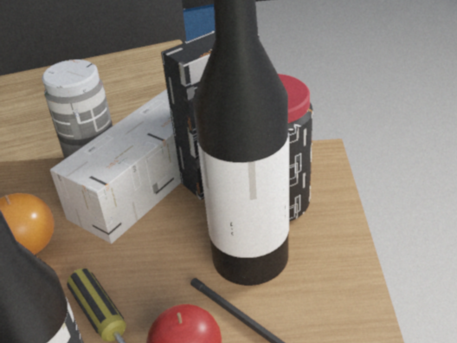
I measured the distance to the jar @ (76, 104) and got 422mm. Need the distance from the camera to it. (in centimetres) 42.2 centimeters
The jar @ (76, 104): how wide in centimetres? 4.3 centimeters
